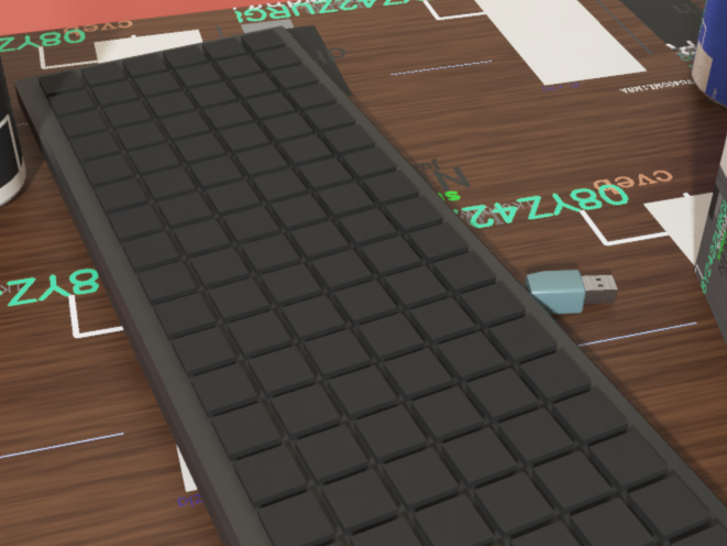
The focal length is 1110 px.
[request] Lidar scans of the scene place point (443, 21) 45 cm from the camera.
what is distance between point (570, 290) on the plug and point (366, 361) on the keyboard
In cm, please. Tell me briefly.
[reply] 6.5 centimetres
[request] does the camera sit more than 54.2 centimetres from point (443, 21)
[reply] no
